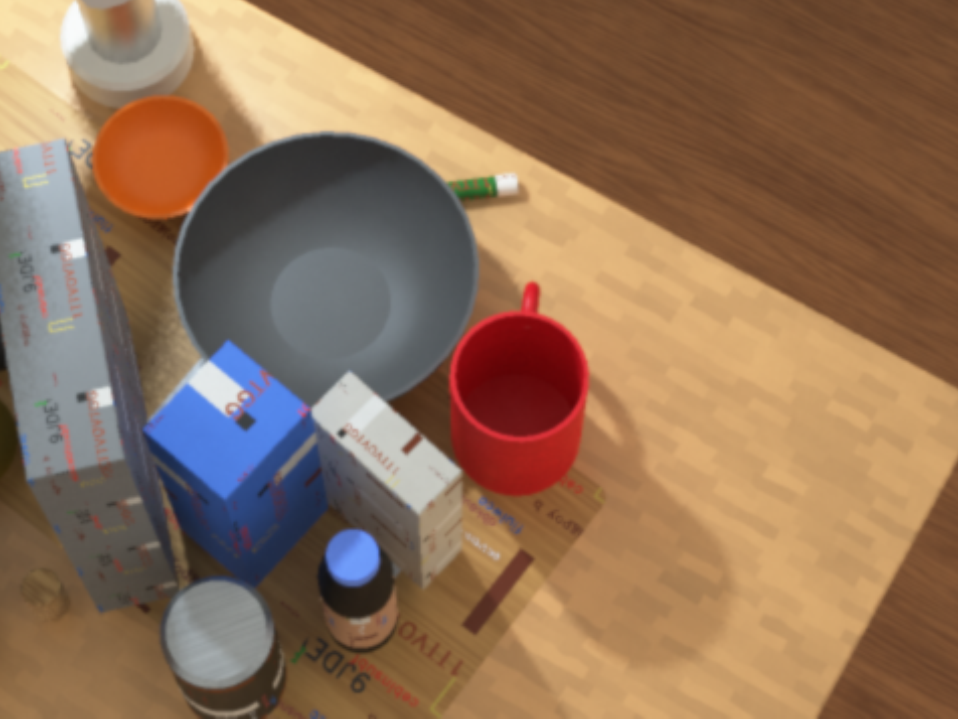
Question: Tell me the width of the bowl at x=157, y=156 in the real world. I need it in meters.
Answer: about 0.08 meters

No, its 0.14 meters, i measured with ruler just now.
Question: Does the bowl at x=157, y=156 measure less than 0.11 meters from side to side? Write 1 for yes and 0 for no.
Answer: 0

